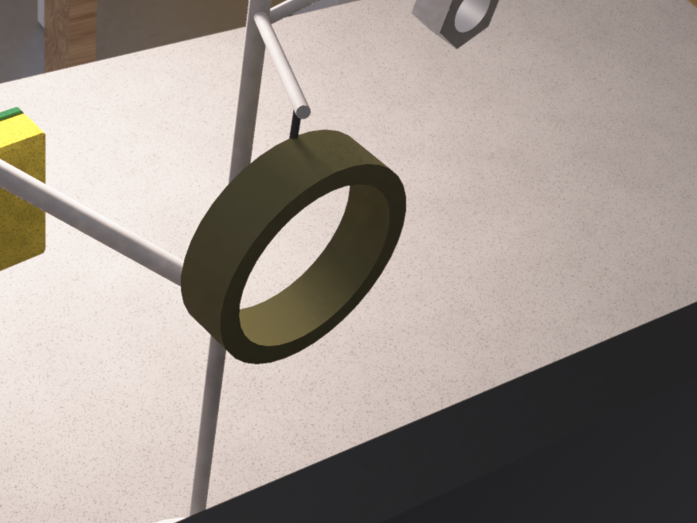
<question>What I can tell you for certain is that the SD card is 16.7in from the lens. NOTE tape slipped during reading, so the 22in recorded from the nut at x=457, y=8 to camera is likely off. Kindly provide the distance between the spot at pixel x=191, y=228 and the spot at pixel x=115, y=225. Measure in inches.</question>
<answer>17</answer>
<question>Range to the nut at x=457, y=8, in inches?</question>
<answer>26.6</answer>
